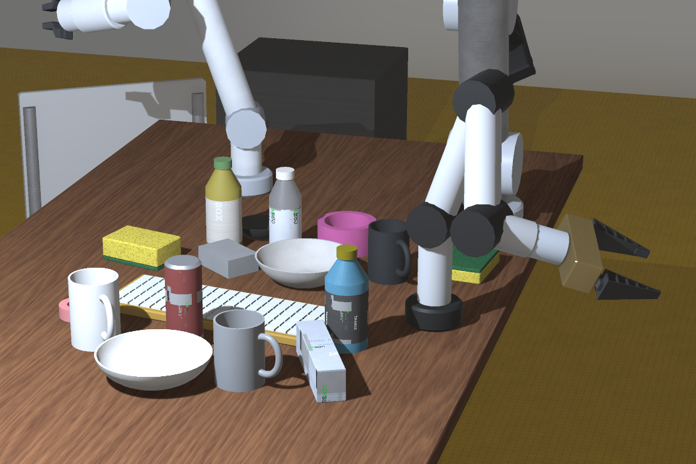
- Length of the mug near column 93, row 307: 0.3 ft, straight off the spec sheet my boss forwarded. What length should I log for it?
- 0.3 ft
